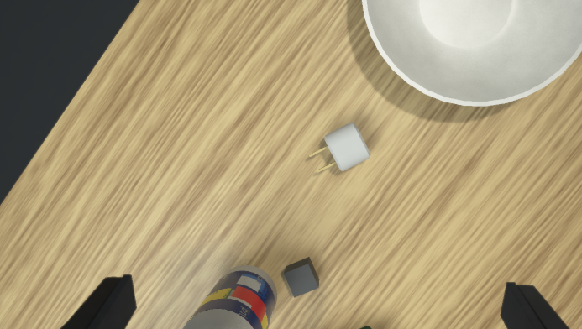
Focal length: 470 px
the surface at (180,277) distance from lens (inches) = 14.6
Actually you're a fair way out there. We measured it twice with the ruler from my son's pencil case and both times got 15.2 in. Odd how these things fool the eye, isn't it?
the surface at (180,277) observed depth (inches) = 15.2
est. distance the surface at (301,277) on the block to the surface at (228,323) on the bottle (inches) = 3.8
